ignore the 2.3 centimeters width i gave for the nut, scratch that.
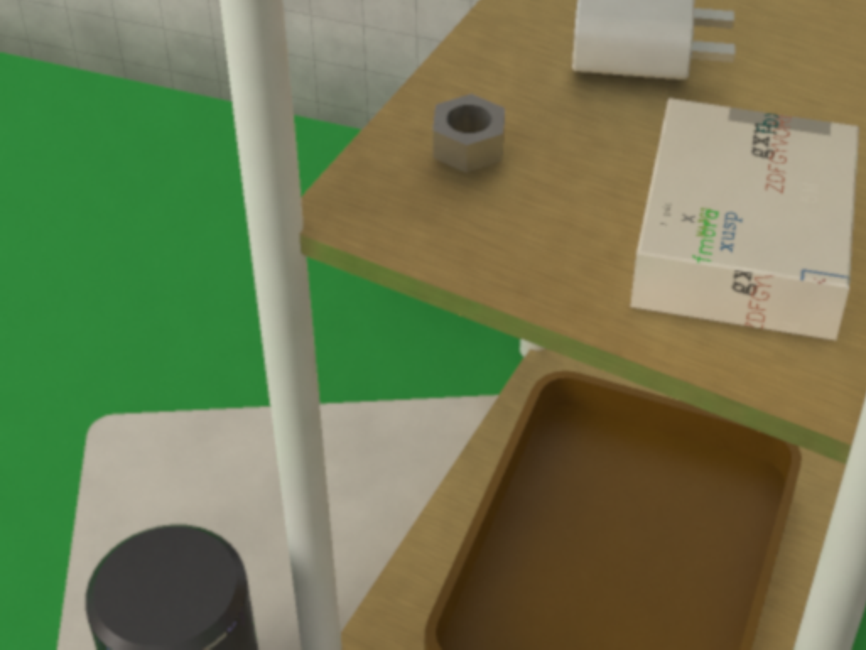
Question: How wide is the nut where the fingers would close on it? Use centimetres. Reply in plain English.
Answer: The width across the nut works out to 2.6 centimeters.

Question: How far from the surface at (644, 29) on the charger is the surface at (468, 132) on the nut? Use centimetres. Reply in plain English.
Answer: Straight-line distance, the surface at (468, 132) on the nut to the surface at (644, 29) on the charger: 7.9 centimeters.

